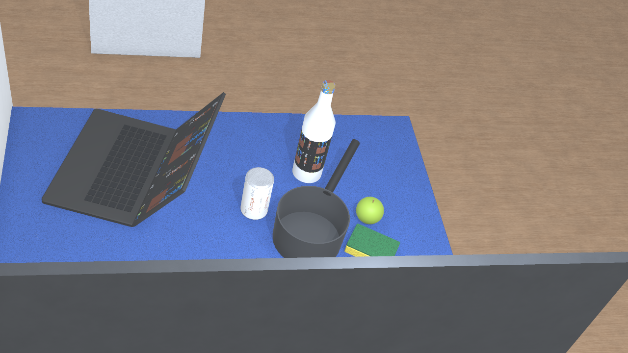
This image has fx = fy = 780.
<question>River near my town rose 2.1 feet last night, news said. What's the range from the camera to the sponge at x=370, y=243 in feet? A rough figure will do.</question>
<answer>6 feet</answer>
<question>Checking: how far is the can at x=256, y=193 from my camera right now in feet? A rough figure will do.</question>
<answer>6 feet</answer>
